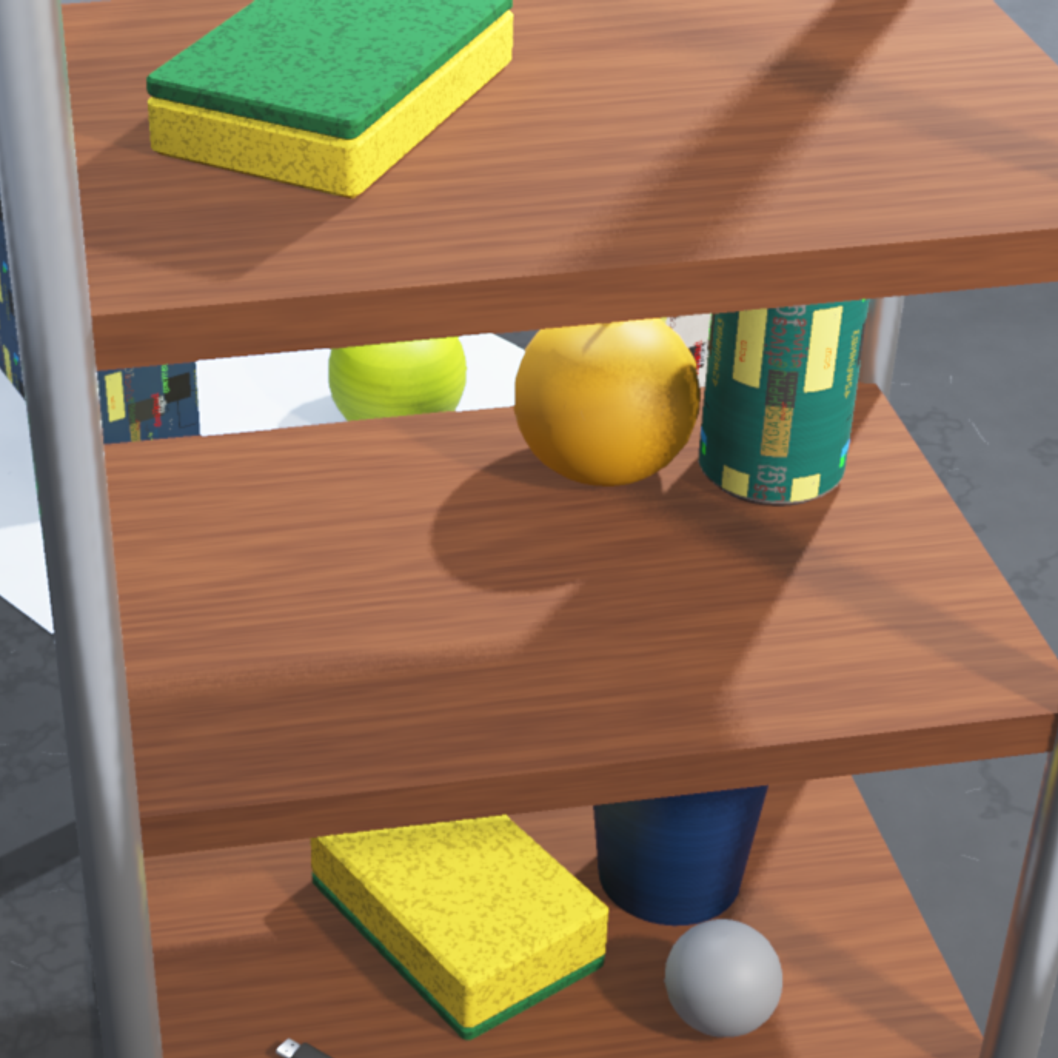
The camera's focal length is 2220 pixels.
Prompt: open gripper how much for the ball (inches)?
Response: Around 1.6 inches

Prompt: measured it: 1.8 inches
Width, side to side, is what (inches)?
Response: 1.8 inches

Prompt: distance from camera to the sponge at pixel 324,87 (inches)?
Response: Around 26.9 inches

